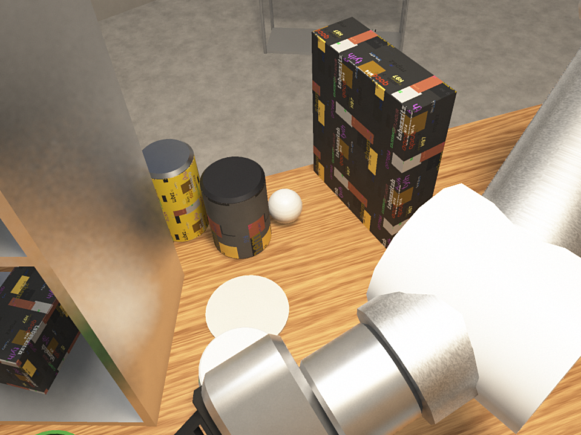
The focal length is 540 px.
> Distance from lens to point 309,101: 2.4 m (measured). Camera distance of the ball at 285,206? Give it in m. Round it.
0.71 m
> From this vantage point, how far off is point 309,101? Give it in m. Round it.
2.4 m
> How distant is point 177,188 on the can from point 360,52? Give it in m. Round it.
0.27 m
